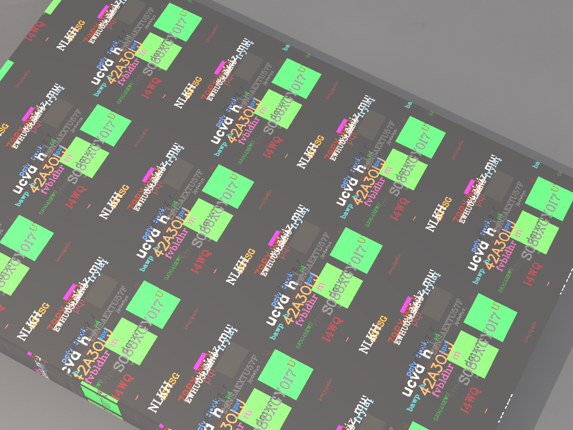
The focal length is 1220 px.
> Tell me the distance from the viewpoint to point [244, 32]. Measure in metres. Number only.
0.526
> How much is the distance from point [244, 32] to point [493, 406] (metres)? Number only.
0.19
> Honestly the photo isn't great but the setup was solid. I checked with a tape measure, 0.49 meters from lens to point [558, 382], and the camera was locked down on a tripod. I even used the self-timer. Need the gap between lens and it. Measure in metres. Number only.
0.49
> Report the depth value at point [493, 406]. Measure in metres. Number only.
0.461
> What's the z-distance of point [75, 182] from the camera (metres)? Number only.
0.498
